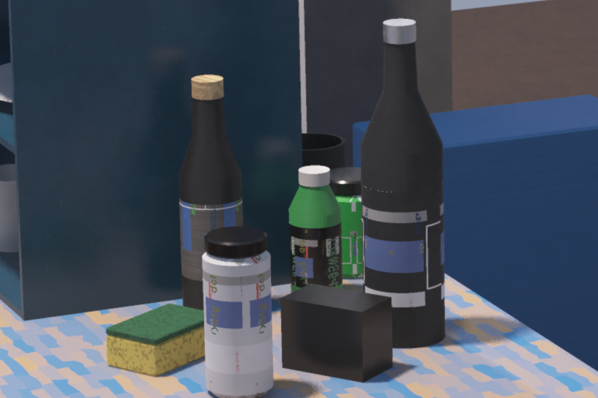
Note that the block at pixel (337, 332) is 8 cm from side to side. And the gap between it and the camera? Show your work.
True size ≈ 8.0 cm, as given
Opposite edges: (281, 324), (392, 342)
Size in the image = sqrt((392 - 281)^2 + (342 - 324)^2) = 112 px
Focal length ≈ 3480 px
Depth = focal length * true size / size in the image = 3480 * 8.0 / 112 = 248.6 cm
